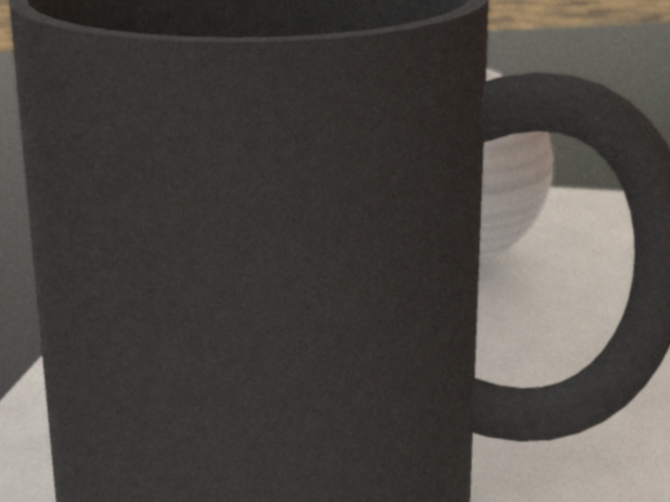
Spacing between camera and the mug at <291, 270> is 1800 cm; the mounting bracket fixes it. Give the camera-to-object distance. Roughly 20.7 cm. The 1800 cm figure must have the wrong number or unit.
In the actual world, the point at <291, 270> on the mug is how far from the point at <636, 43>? 51.2 cm
